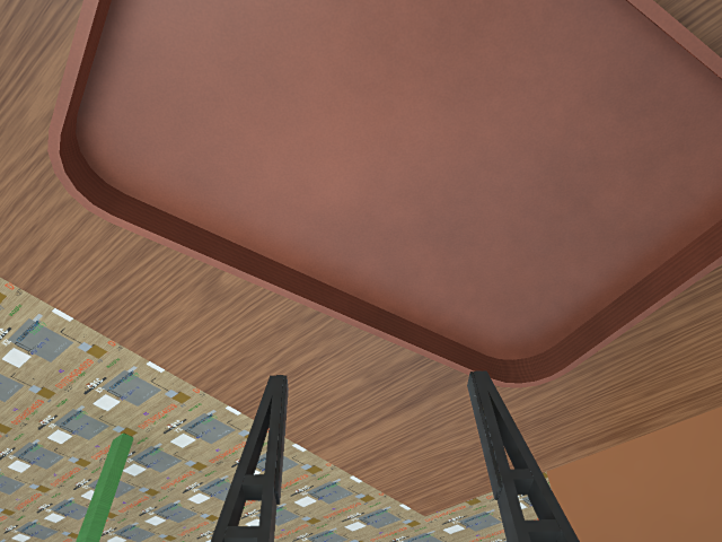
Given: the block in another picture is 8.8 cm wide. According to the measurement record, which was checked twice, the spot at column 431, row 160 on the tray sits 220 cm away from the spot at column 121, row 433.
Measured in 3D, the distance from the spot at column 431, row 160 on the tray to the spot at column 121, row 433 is 220 cm.
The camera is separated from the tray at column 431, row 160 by 21.7 cm.
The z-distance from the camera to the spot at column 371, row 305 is 26.9 cm.
